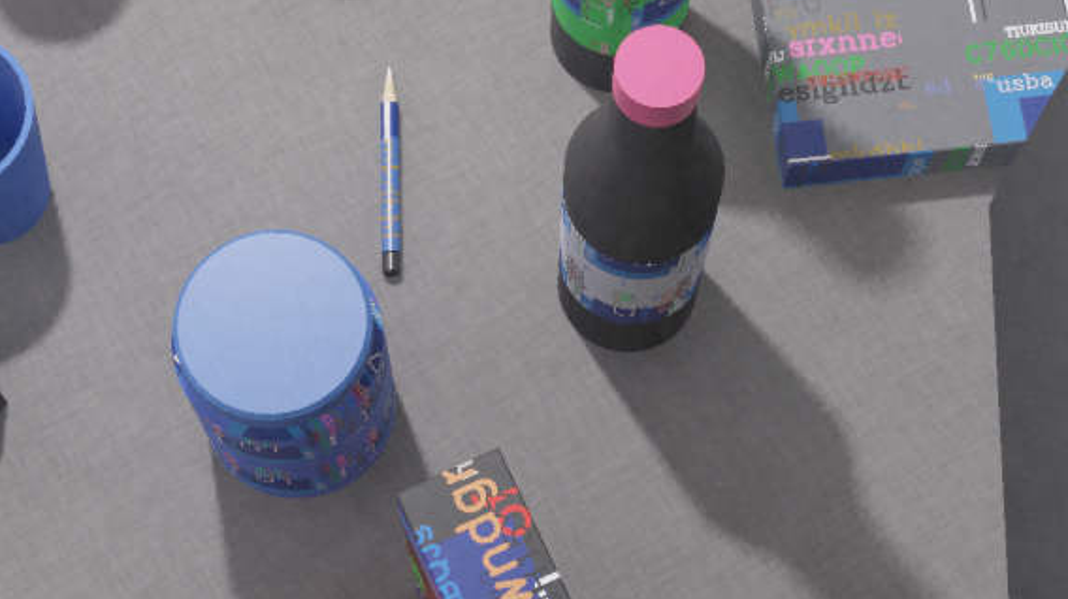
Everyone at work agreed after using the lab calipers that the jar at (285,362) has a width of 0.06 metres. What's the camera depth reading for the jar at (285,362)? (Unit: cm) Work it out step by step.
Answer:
True span ~ 6.0 cm, as given
Edge pixels: (194, 410), (381, 316)
Apparent span = sqrt((381 - 194)**2 + (410 - 316)**2) = 209 px
Focal length ~ 2210 px
Depth = focal length * true span / apparent span = 2210 * 6.0 / 209 = 63.4 cm
